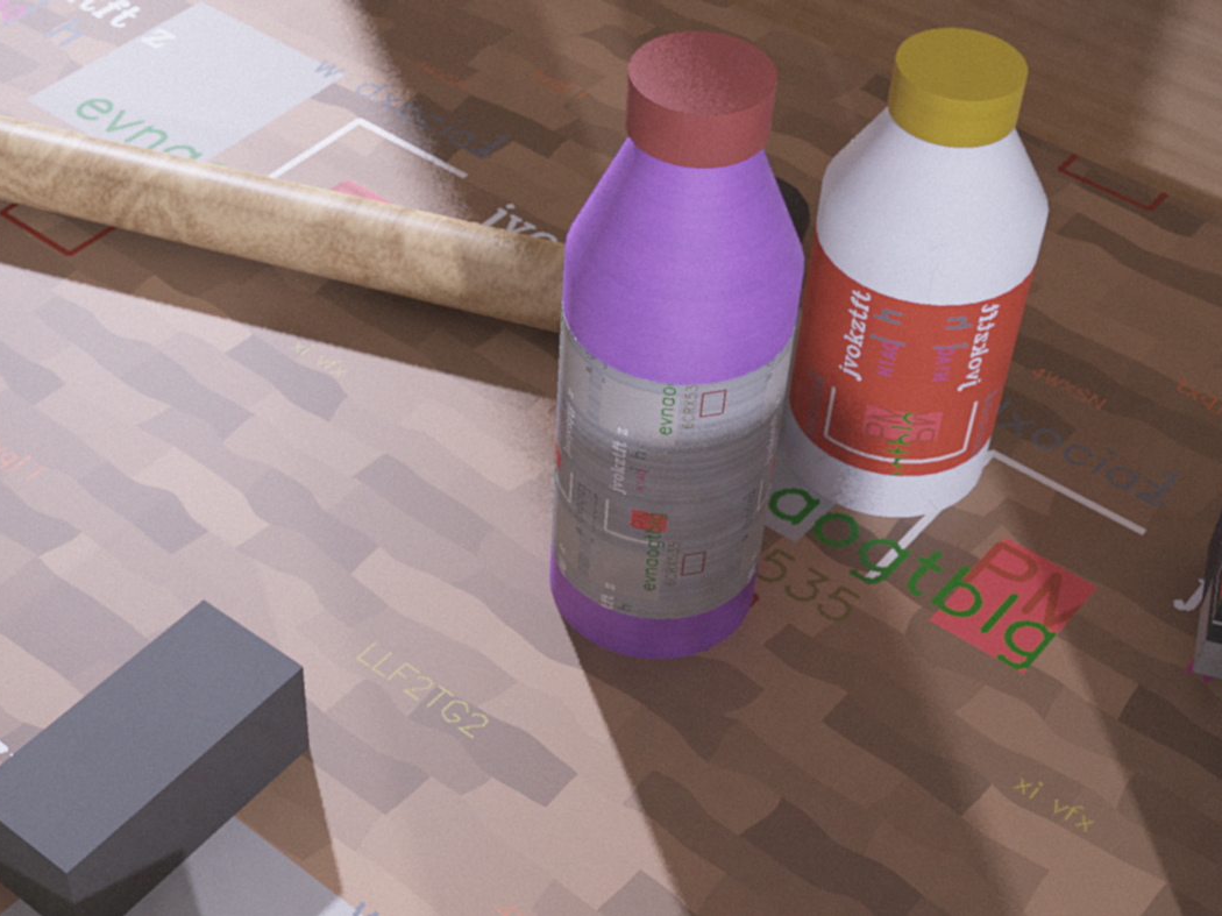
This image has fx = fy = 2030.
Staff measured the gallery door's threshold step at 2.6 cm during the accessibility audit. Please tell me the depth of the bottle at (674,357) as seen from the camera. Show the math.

Actual size ≈ 5.0 cm
Opposite edges: (561, 328), (789, 361)
Size in pixels = sqrt((789 - 561)^2 + (361 - 328)^2) = 230 px
Depth = focal length * actual size / size in pixels = 2030 * 5.0 / 230 = 44.1 cm
